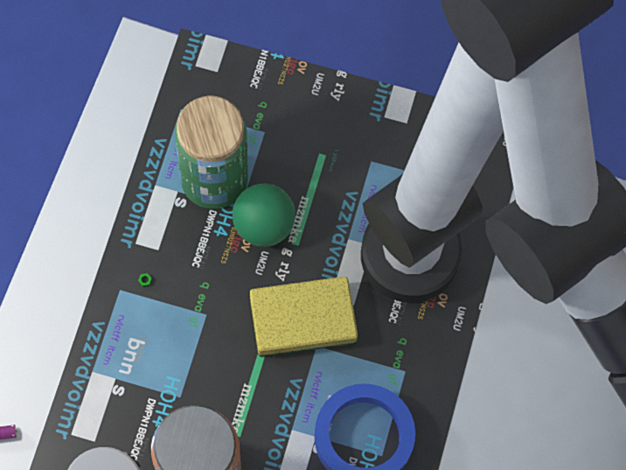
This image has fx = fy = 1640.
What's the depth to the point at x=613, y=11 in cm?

277

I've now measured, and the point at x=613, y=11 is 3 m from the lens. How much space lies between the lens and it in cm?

300

